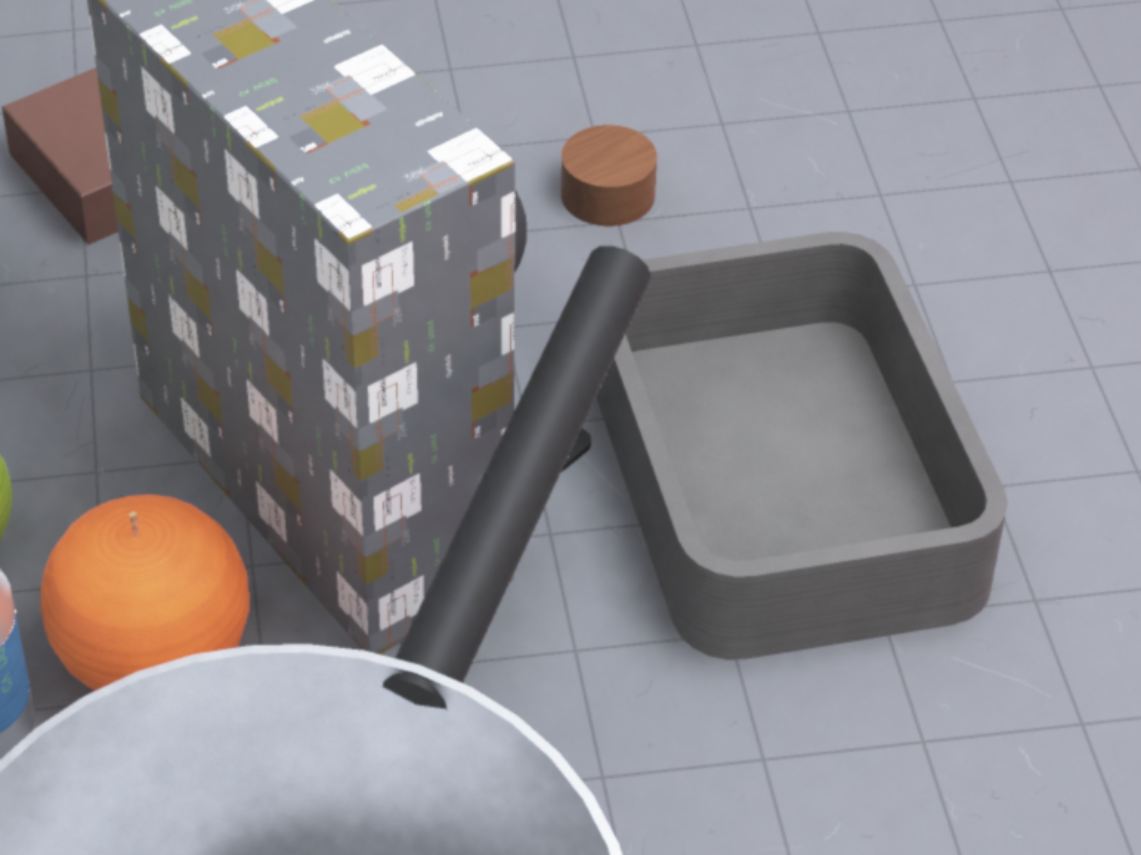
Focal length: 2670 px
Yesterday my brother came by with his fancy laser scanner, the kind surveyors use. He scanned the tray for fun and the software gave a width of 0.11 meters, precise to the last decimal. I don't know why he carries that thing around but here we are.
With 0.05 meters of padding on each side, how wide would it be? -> 0.21 meters
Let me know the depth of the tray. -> About 0.897 meters
